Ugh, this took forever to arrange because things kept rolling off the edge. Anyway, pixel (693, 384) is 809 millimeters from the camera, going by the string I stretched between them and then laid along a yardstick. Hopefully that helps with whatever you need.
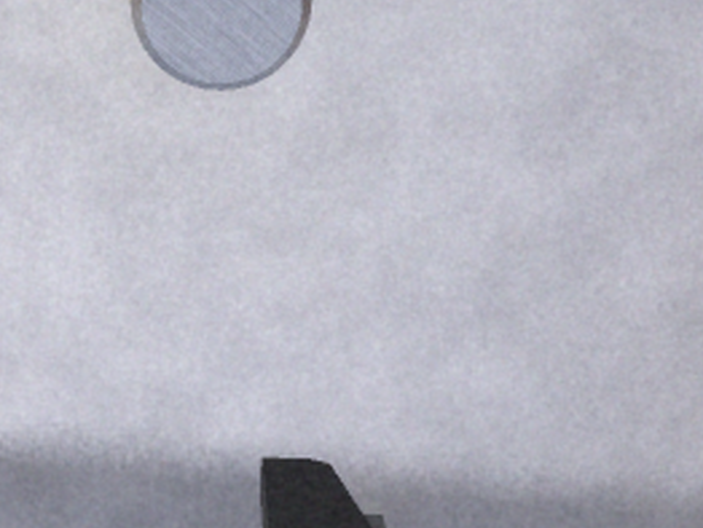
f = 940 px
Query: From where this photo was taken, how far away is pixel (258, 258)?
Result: 695 millimeters
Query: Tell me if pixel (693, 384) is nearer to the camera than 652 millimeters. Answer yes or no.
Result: no
